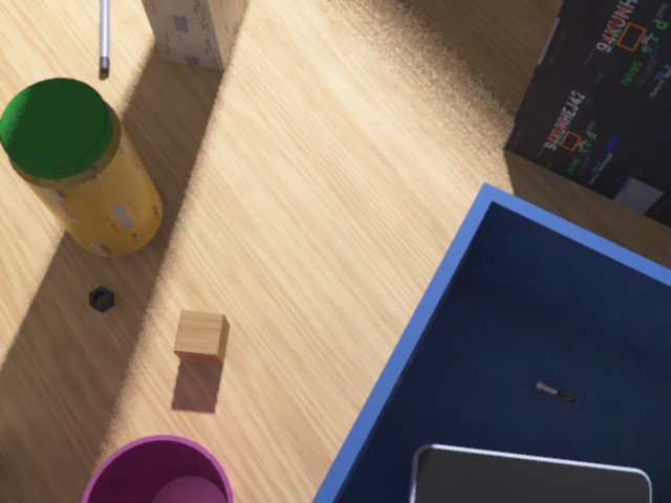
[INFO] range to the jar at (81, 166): 0.429 m
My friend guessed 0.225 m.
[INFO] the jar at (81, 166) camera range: 0.429 m
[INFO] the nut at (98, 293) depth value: 0.534 m
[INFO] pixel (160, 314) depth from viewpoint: 0.533 m
